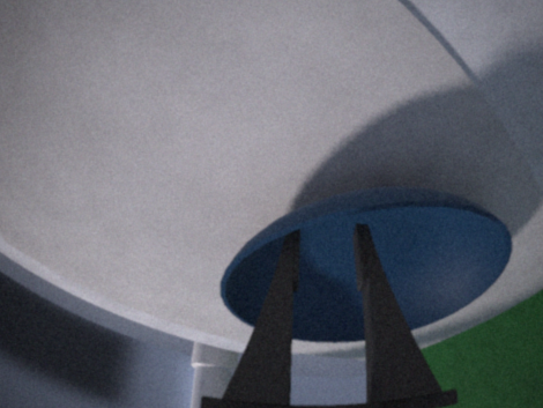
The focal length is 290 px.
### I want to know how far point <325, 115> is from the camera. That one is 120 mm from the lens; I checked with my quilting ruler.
The depth is 120 mm.

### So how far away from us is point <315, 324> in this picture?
It's 226 mm away.

